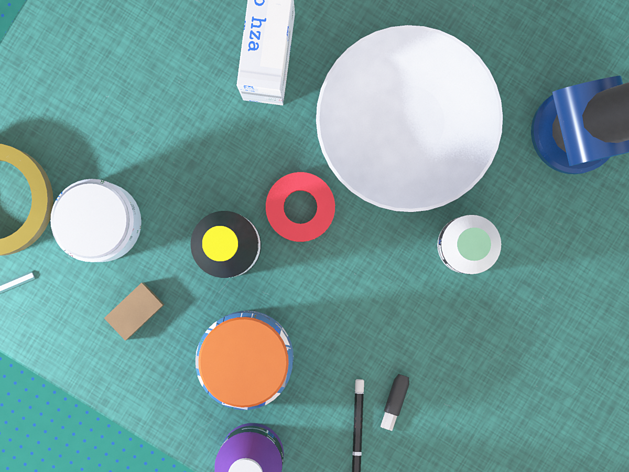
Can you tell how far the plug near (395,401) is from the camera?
I'd estimate 2.15 meters.
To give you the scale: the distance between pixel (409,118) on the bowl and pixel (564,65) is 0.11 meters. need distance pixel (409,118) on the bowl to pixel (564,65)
According to the information above, 0.11 meters.
